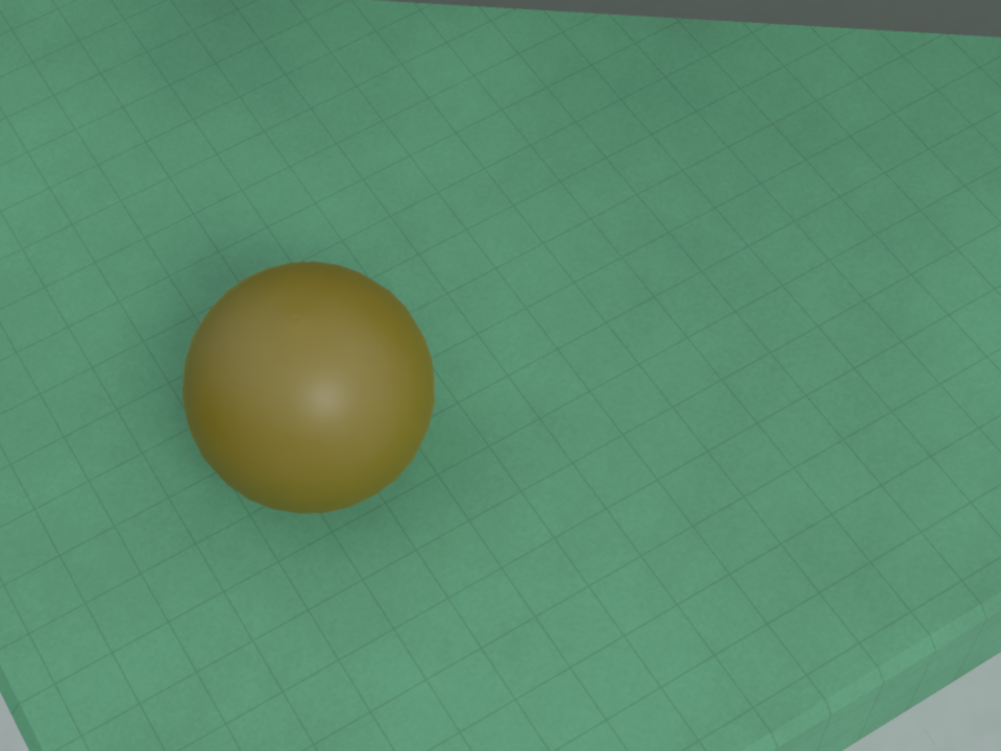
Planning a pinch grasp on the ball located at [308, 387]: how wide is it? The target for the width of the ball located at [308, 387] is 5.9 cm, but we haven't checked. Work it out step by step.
Distance from the camera ~ 27.7 cm
Endpoints: (182, 388), (434, 388)
Apparent size = 434 - 182 = 252 px
Focal length ~ 1810 px
True size = distance from the camera * apparent size / focal length = 27.7 * 252 / 1810 = 3.9 cm
